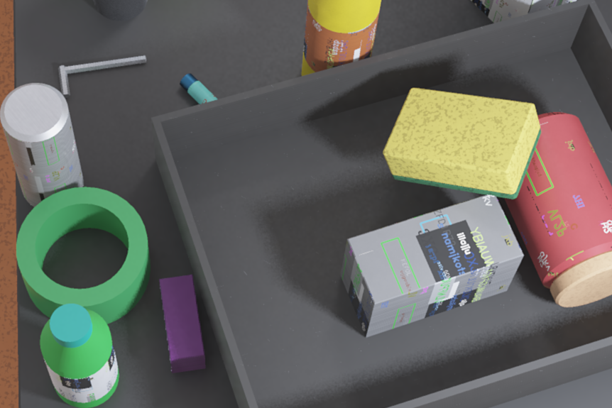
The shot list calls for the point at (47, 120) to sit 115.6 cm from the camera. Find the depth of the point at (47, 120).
107.5 cm or so.
